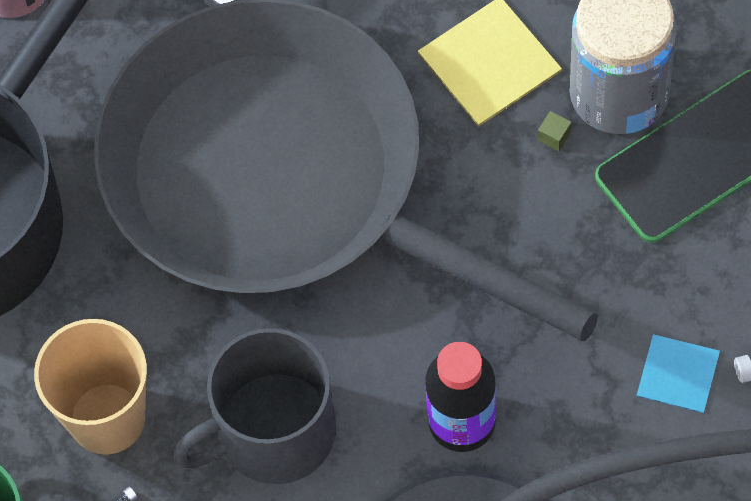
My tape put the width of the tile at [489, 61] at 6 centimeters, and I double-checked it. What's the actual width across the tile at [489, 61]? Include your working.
Physical span = 6.0 cm (your figure)
Answer: 6.0 cm
